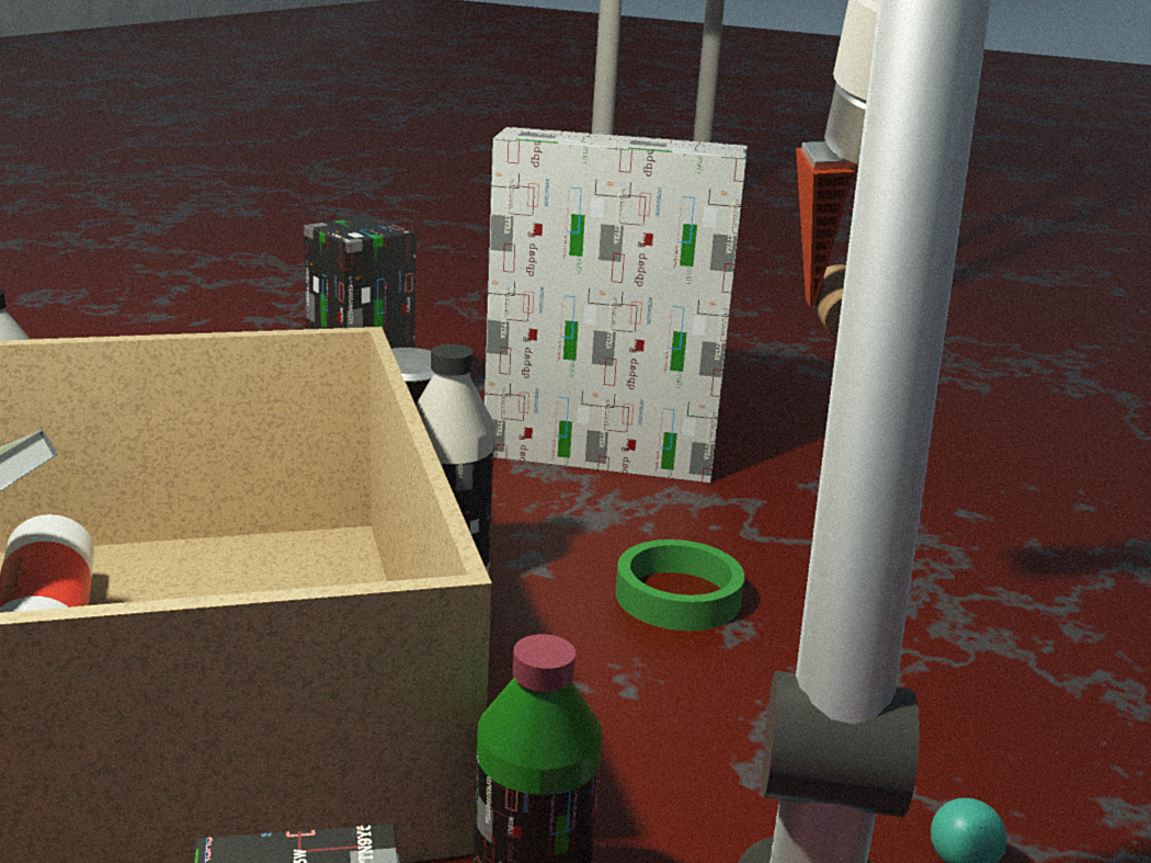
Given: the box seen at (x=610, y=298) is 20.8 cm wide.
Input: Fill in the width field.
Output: 20.8 cm
